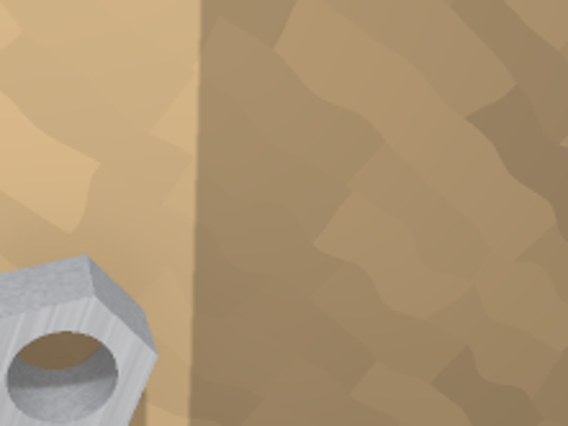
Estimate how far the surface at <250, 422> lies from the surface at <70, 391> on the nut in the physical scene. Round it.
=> 4 cm
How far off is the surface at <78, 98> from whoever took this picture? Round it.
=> 10 cm
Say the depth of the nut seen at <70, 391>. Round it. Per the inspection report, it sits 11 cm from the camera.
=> 11 cm
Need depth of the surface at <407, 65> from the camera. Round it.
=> 11 cm
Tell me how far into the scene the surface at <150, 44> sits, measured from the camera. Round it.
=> 10 cm
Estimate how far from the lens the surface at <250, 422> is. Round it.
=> 13 cm
